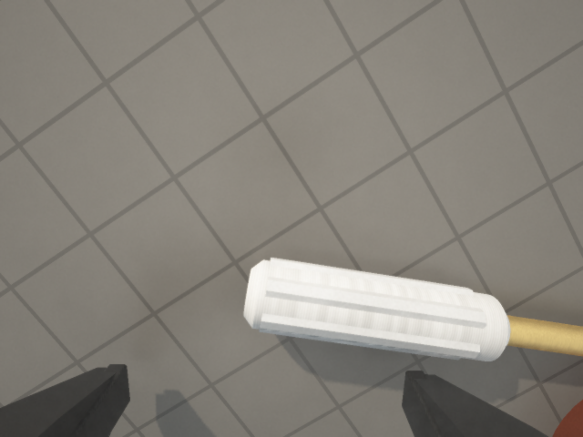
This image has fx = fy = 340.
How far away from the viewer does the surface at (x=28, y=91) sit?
Roughly 9.6 centimetres.
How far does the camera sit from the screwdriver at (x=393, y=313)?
Roughly 9.1 centimetres.
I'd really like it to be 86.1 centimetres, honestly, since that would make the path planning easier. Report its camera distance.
Roughly 9.1 centimetres.
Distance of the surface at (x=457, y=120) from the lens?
Roughly 10 centimetres.
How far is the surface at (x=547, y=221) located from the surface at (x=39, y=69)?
Roughly 15.6 centimetres.
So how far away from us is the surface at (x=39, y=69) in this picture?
Roughly 9.5 centimetres.
